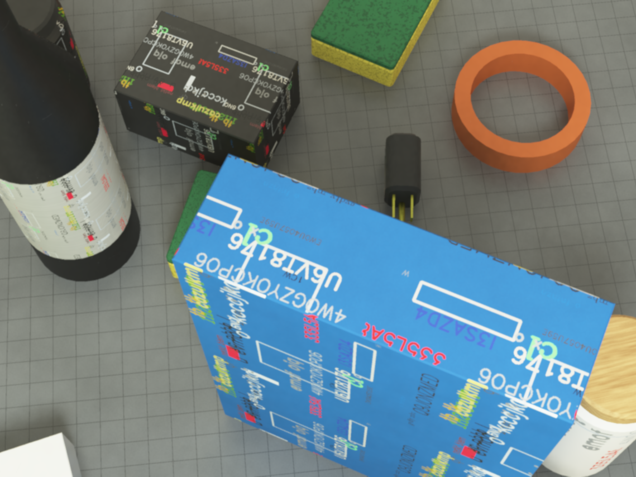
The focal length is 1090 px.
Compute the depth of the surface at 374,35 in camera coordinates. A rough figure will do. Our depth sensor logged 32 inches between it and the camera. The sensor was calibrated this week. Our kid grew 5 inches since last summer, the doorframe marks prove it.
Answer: 32 inches
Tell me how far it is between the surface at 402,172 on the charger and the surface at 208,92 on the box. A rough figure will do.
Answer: 6 inches
